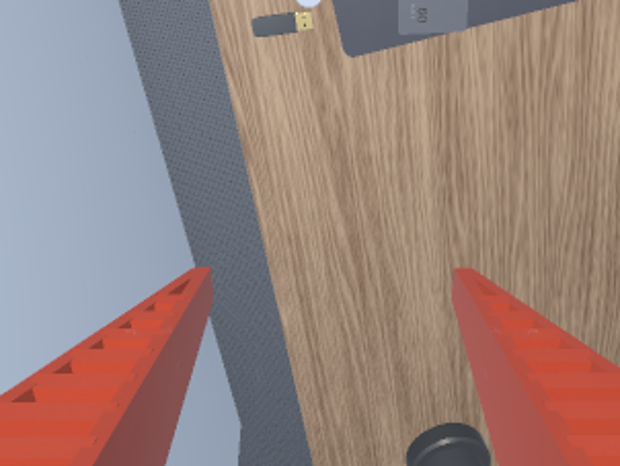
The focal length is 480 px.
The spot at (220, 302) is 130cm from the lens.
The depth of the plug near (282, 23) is 28.4cm.
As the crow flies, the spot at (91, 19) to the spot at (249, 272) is 68.5cm.
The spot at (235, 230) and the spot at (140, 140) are 33.4cm apart.
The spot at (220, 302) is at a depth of 130cm.
